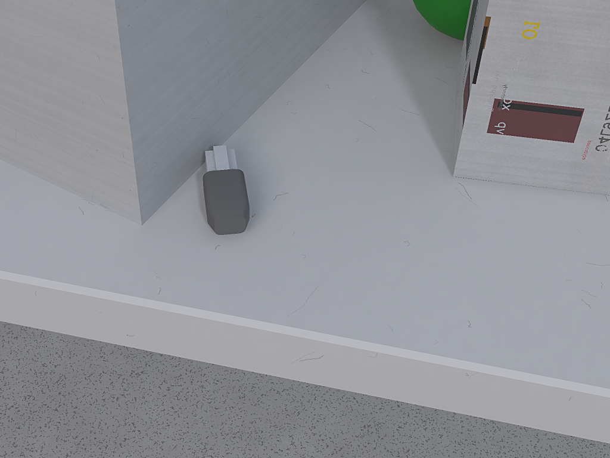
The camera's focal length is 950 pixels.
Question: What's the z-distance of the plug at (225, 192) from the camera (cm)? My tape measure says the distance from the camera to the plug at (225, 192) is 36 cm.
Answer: No need to estimate: it's 36 centimetres.

